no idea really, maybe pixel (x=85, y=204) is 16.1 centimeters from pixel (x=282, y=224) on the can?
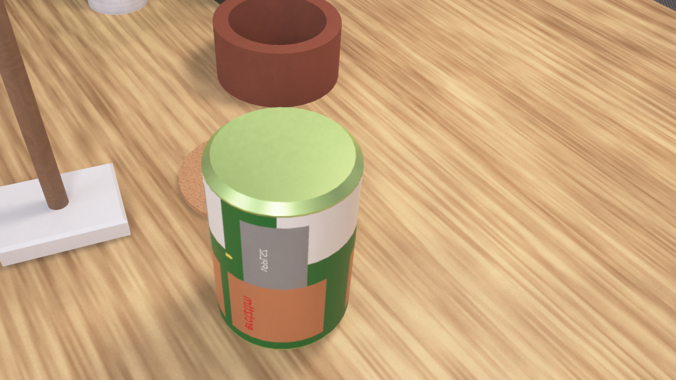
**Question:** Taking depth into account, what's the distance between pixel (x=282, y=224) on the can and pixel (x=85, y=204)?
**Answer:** about 17.7 centimeters

